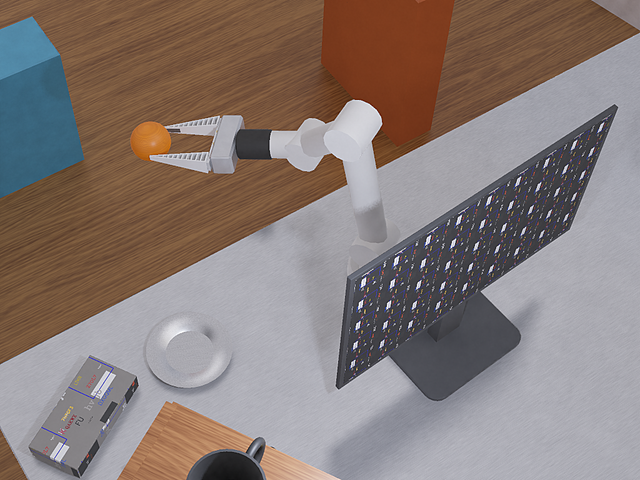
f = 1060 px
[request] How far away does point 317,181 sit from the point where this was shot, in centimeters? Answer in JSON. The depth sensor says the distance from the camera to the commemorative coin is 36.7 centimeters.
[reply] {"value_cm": 310.6}
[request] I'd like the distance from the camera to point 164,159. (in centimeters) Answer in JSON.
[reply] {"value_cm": 198}
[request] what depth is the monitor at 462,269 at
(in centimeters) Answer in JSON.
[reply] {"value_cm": 169.2}
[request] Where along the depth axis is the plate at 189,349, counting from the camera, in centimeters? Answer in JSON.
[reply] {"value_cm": 187.4}
